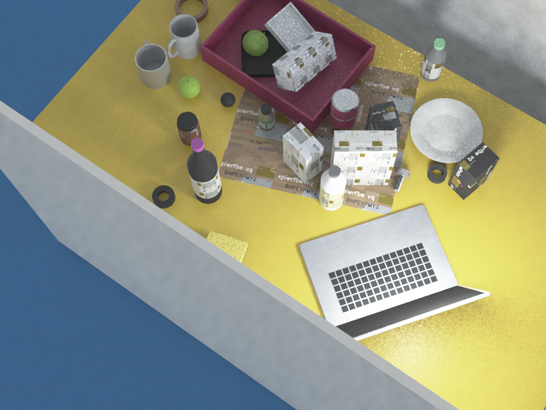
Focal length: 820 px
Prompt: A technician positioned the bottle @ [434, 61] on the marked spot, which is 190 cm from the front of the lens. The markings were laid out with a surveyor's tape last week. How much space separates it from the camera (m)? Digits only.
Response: 1.9

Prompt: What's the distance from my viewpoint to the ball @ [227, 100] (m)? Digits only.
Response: 1.94

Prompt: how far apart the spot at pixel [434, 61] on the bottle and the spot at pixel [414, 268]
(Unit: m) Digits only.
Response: 0.49

